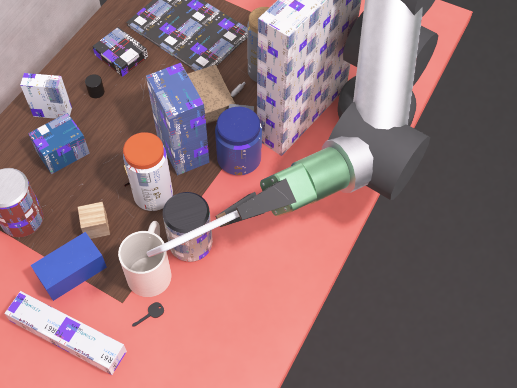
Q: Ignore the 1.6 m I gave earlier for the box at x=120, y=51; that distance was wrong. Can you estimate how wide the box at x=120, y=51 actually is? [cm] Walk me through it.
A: Depth ≈ 146.2 cm
Edge pixels: (103, 37), (137, 64)
Span in the image = √((137 − 103)² + (64 − 37)²) = 43 px
Focal length ≈ 760 px
Real span = depth × span in the image / focal length = 146.2 × 43 / 760 = 8.3 cm
